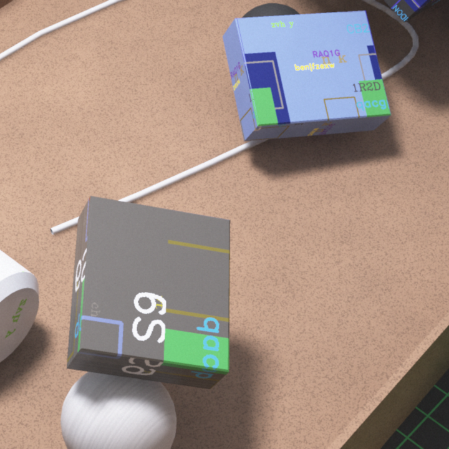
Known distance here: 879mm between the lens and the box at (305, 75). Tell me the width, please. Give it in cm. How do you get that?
Depth = 87.9 cm (given)
Opposite edges: (231, 80), (379, 67)
Apparent size = √((379 − 231)² + (80 − 67)²) = 149 px
Focal length ≈ 1160 px
Physical size = depth × apparent size / focal length = 87.9 × 149 / 1160 = 11.3 cm
